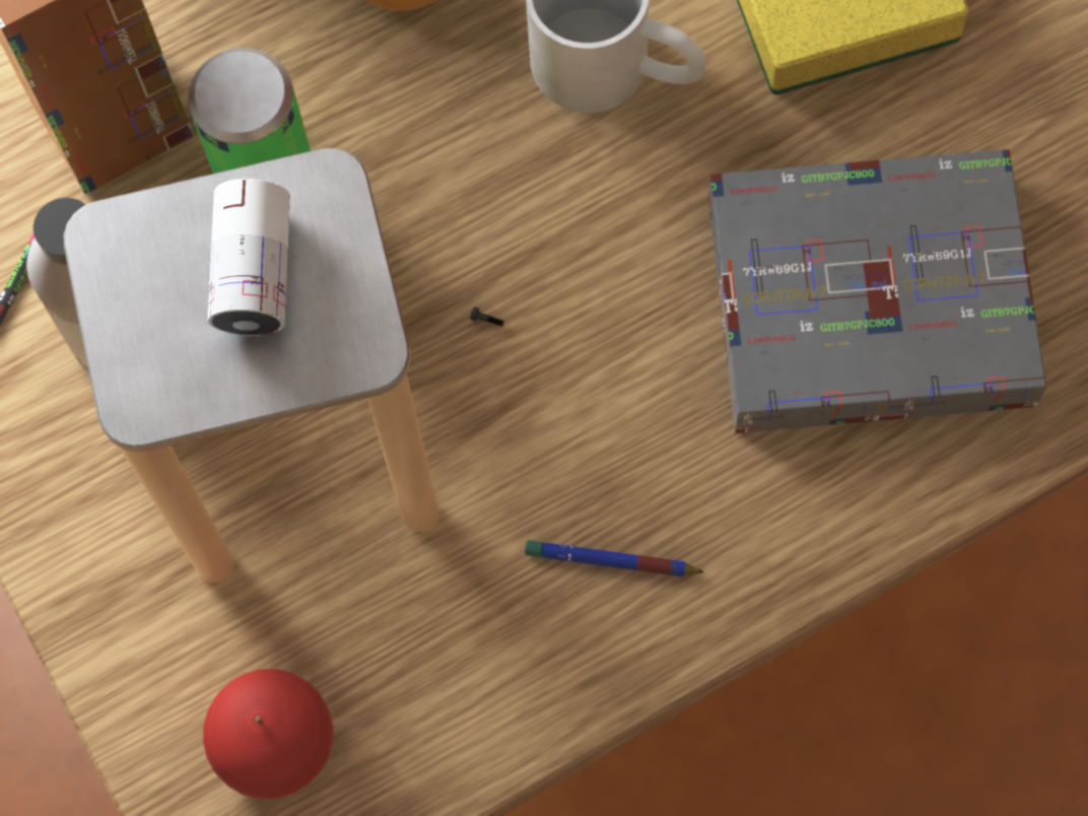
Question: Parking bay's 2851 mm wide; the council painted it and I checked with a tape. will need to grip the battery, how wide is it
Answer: 32 mm

